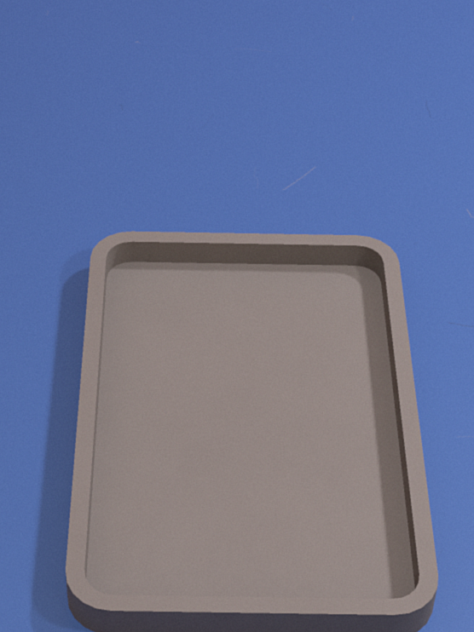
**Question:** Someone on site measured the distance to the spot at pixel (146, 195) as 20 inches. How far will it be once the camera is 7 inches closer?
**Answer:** 13 inches

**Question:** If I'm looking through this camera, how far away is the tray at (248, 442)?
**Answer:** 17 inches

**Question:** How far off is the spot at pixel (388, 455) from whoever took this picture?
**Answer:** 17 inches

